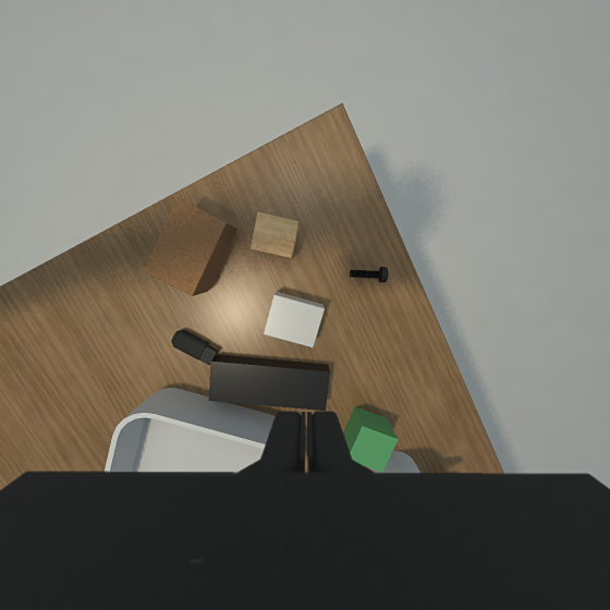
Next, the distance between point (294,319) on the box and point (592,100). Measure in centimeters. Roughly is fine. Close to 141 centimetres.
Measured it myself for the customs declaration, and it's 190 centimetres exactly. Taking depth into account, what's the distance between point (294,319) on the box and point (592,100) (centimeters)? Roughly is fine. I'll go with the given 190 centimetres.
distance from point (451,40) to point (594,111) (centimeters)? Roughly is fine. Straight line: 76 centimetres.
